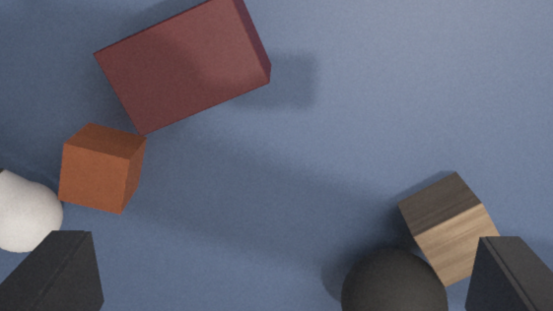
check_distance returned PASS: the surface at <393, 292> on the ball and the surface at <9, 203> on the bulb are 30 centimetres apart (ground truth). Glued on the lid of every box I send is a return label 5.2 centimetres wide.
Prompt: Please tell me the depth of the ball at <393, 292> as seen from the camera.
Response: Around 35.1 centimetres.

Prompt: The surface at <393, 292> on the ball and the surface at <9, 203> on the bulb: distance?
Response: 30 centimetres.

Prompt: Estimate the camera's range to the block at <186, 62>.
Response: Around 29.6 centimetres.

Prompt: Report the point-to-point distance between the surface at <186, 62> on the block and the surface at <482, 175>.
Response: Around 26.2 centimetres.

